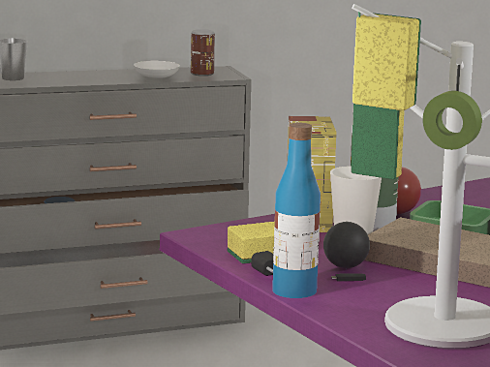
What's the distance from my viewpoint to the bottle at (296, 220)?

approx. 1.79 metres

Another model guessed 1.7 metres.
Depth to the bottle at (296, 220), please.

approx. 1.79 metres

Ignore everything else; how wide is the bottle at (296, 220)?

approx. 0.06 metres

